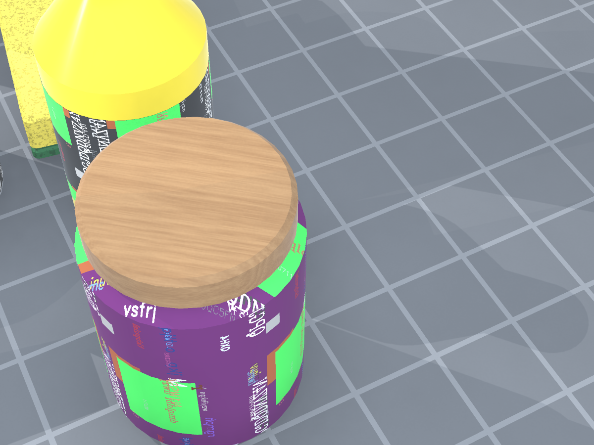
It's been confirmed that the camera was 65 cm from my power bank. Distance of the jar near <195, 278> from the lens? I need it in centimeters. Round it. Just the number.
29
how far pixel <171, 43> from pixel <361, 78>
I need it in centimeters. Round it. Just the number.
16
